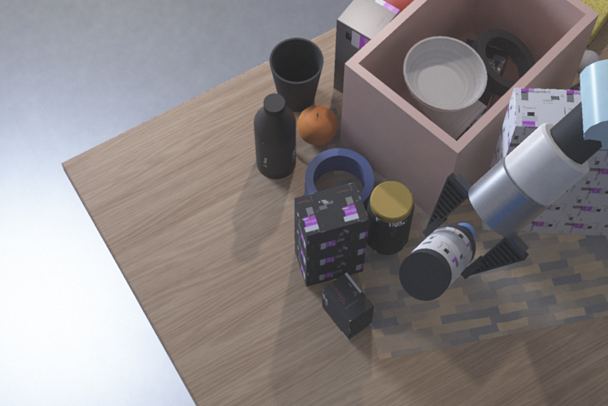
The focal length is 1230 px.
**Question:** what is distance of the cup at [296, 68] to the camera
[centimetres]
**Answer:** 189 cm.

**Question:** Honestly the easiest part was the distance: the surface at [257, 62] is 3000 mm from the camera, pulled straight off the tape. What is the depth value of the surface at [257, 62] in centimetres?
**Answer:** 300 cm.

